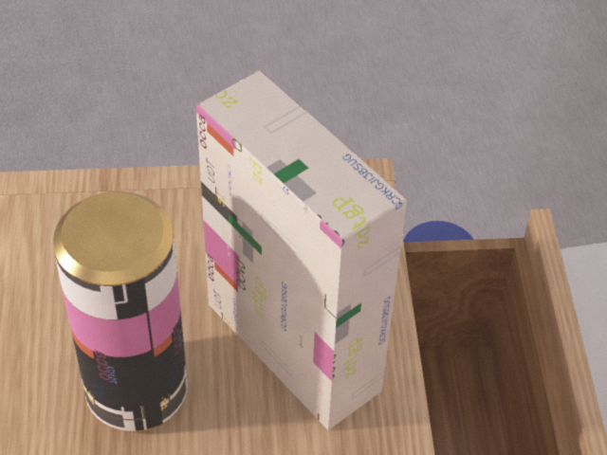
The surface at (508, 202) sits 2.072 m from the camera.
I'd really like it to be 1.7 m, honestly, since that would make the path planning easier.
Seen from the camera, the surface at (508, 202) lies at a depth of 2.072 m.
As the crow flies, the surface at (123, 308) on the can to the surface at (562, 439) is 0.278 m.
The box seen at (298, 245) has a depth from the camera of 0.562 m.
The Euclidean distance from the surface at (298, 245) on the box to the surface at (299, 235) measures 0.008 m.
